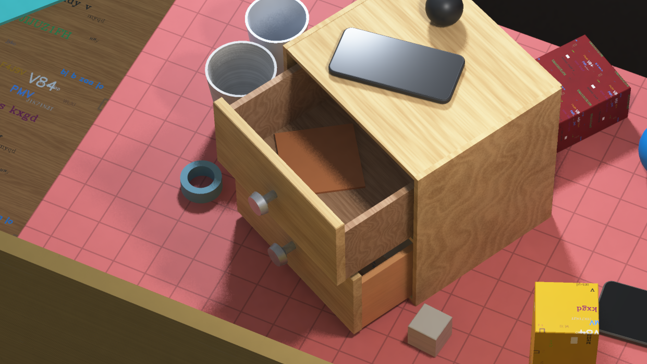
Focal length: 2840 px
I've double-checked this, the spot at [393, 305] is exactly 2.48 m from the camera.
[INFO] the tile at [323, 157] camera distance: 2.46 m
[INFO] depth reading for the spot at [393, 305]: 2.48 m
